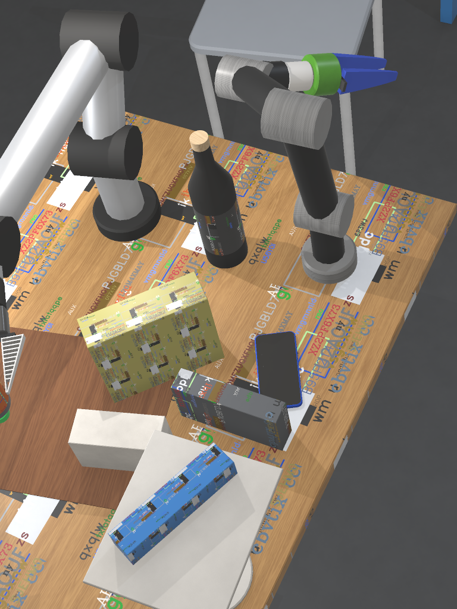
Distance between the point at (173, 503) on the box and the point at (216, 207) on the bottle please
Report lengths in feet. 1.8 ft
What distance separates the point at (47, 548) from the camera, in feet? 5.4 ft
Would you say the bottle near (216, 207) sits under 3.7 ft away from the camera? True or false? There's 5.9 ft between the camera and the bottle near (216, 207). false
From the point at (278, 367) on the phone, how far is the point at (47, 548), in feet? 1.6 ft
